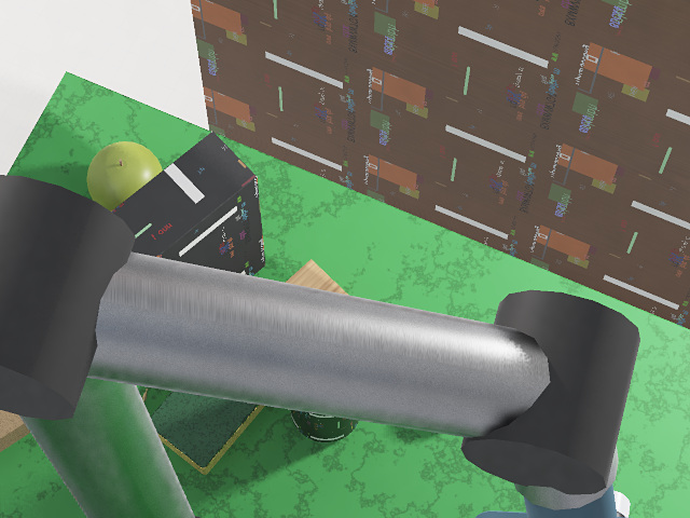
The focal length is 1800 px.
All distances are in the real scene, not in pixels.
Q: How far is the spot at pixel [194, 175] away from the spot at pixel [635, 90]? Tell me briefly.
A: Around 565 mm.
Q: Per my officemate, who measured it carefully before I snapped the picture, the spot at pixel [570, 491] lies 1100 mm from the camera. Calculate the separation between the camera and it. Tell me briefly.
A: You said it's 1100 mm.
